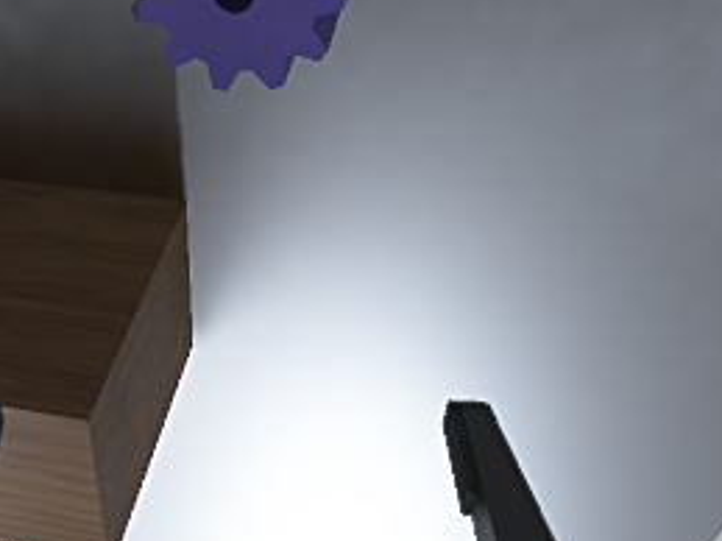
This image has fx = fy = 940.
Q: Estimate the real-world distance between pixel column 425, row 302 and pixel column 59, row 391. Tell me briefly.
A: Roughly 10.4 cm in a straight line.
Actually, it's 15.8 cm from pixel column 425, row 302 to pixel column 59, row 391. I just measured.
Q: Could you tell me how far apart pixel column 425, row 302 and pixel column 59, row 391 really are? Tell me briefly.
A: According to the information above, 15.8 cm.
